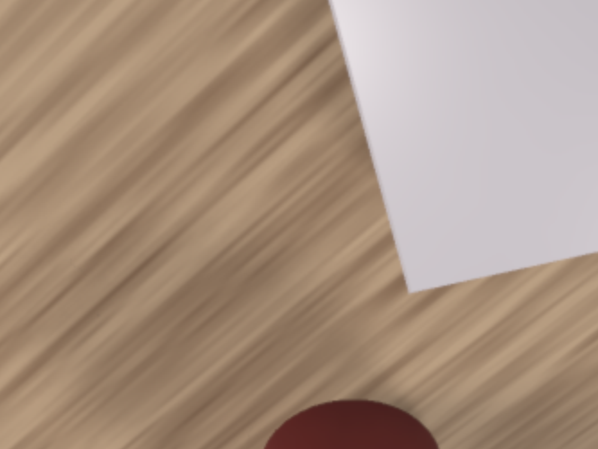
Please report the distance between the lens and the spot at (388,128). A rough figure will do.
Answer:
0.2 m
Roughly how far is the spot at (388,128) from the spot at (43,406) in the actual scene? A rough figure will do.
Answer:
0.16 m
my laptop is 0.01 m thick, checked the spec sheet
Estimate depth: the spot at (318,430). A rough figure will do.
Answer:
0.28 m
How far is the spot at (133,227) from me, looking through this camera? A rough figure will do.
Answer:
0.26 m
